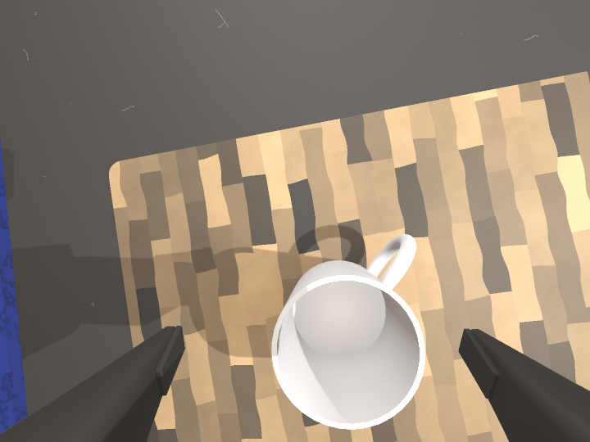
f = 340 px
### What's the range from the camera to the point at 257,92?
Approximately 310 mm.

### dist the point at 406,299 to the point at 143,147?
Approximately 271 mm.

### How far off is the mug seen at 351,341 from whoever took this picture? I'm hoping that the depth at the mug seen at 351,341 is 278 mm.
Approximately 291 mm.

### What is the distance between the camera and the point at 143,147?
Approximately 317 mm.

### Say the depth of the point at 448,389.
Approximately 287 mm.

